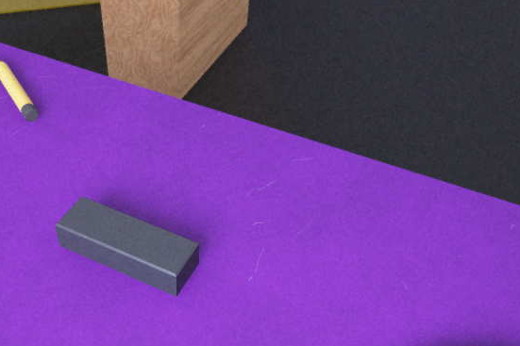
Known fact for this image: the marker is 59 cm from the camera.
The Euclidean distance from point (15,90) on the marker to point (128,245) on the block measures 24.5 cm.
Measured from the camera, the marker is 59 cm away.
